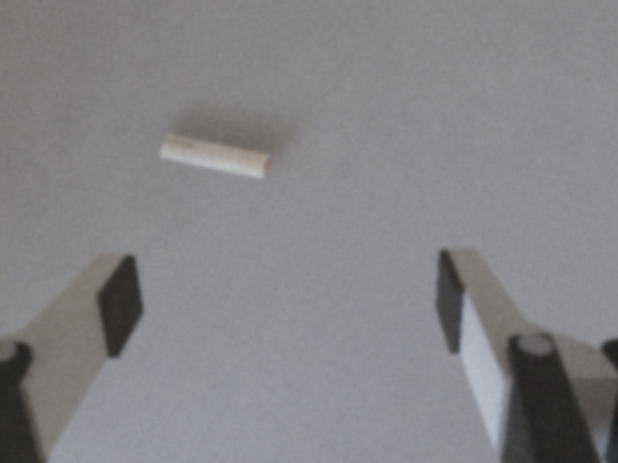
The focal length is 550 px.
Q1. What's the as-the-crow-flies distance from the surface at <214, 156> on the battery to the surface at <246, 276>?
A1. 6.6 centimeters

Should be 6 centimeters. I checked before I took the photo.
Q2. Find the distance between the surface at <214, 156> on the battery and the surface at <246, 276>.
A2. 6 centimeters

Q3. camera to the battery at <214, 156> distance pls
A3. 21.1 centimeters

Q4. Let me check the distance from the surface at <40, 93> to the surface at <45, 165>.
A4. 3 centimeters

